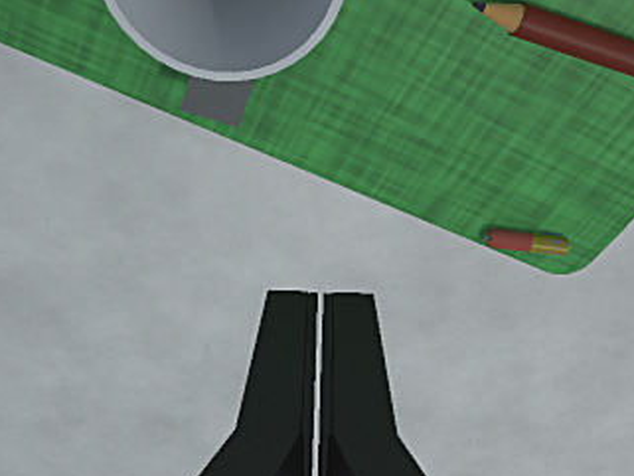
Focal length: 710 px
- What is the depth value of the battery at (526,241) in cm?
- ~38.6 cm
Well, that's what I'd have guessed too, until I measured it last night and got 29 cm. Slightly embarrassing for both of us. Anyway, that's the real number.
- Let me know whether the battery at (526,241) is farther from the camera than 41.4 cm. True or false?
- false
